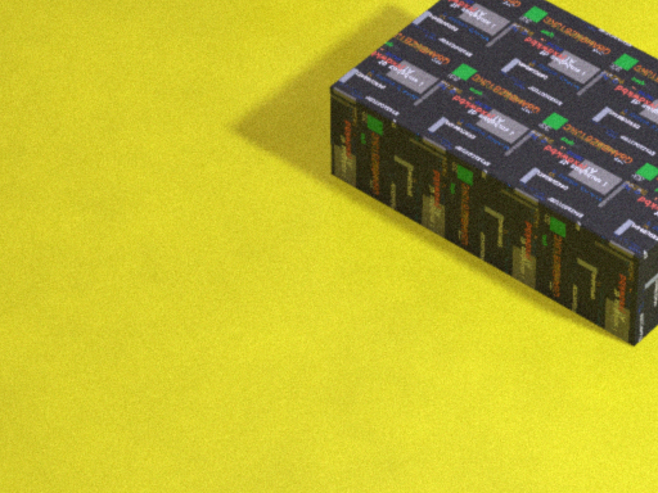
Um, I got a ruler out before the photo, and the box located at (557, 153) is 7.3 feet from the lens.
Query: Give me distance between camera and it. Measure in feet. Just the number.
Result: 7.3
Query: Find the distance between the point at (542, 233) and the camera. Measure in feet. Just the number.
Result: 7.3
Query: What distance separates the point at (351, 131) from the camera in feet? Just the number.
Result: 7.5
